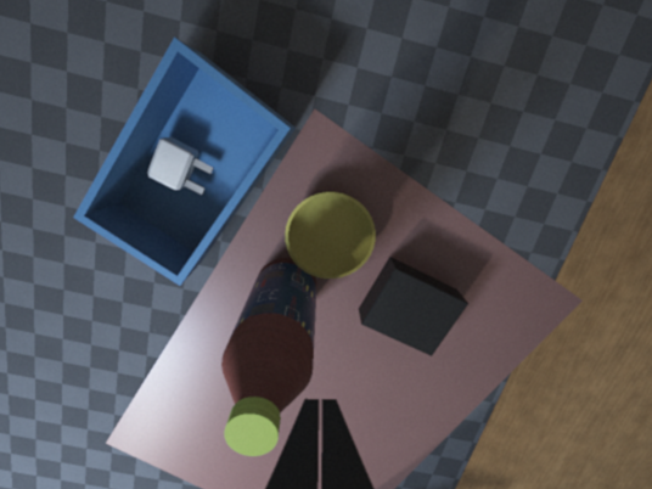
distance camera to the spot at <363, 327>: 40.4 cm
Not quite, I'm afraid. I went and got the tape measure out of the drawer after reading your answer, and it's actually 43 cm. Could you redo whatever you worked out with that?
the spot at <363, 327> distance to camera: 43 cm
